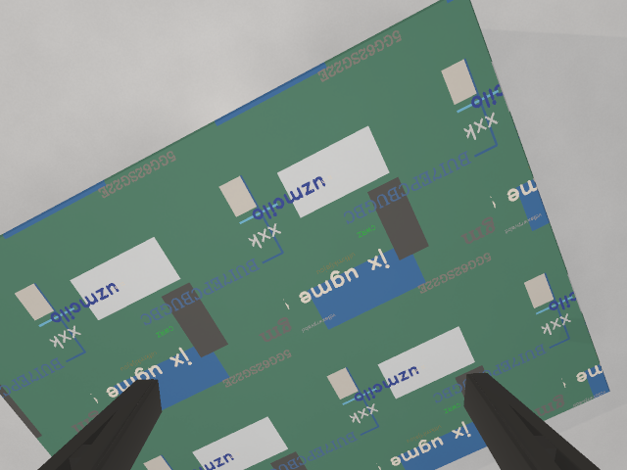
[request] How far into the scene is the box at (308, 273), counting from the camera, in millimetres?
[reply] Its depth is about 142 millimeters.
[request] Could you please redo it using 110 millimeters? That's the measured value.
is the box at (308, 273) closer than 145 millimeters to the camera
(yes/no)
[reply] yes
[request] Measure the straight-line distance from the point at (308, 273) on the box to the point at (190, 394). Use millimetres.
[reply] I get 53 millimeters.
